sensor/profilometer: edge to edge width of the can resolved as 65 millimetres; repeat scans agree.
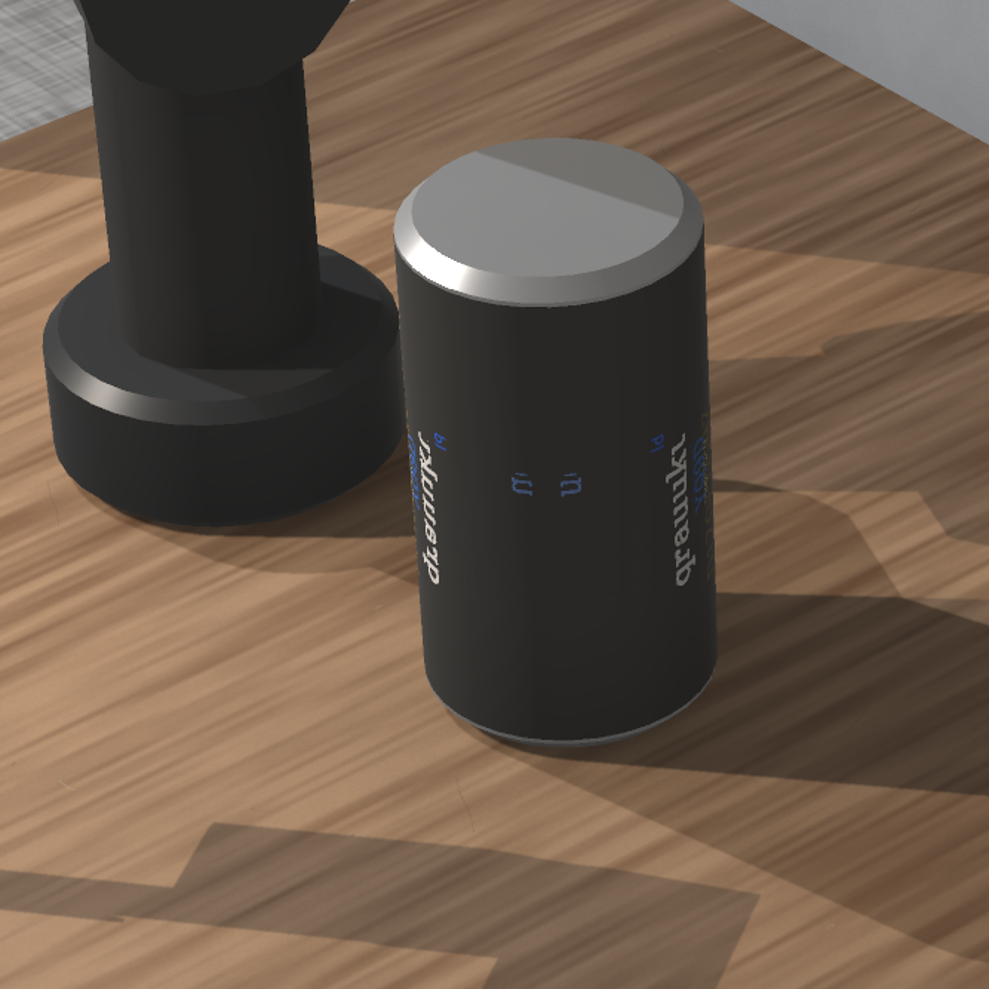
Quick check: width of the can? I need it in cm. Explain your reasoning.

Physical span = 6.5 cm (as stated)
Answer: 6.5 cm
